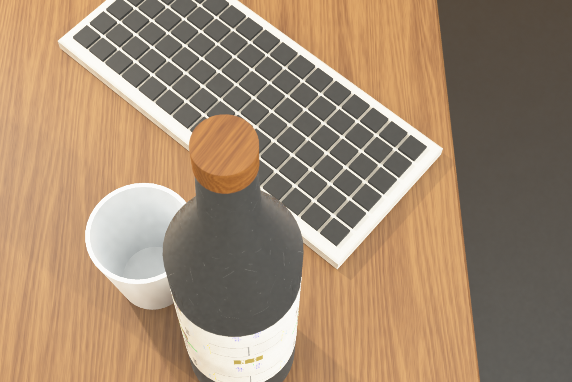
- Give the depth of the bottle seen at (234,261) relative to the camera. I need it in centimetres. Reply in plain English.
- 45.4 cm.
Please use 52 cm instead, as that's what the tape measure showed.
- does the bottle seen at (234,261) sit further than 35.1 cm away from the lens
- Yes.
